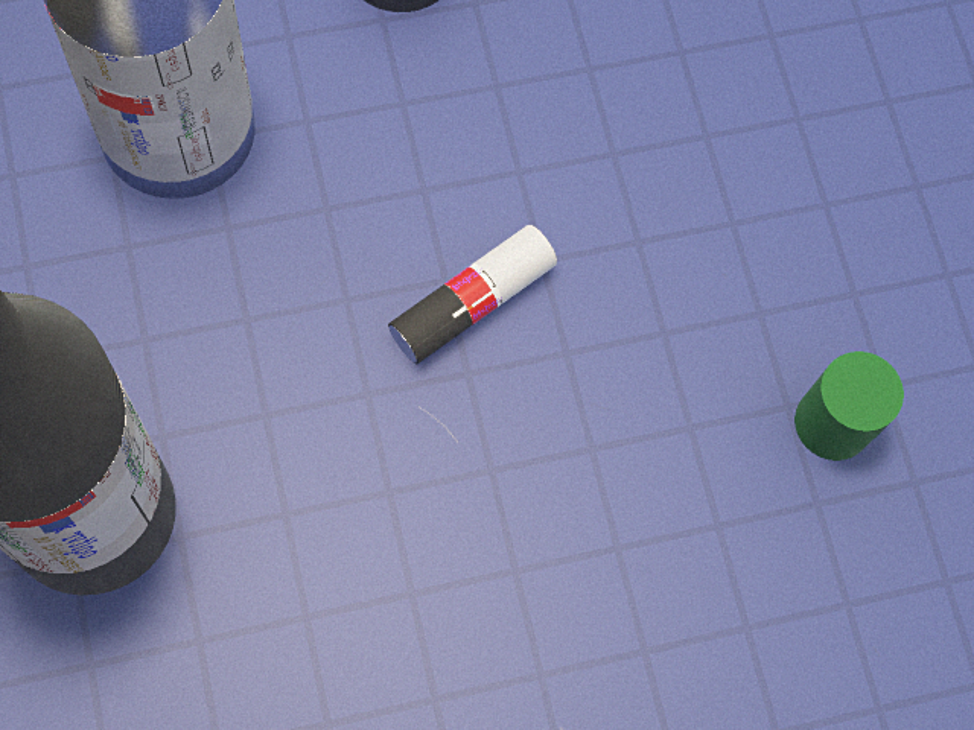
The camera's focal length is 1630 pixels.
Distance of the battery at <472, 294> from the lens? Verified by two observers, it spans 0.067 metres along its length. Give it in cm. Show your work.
Physical size = 6.7 cm (given)
Edges: (399, 346), (547, 240)
Size in the image = √((547 − 399)² + (346 − 240)²) = 182 px
Depth = focal length × physical size ÷ size in the image = 1630 × 6.7 ÷ 182 = 60.0 cm
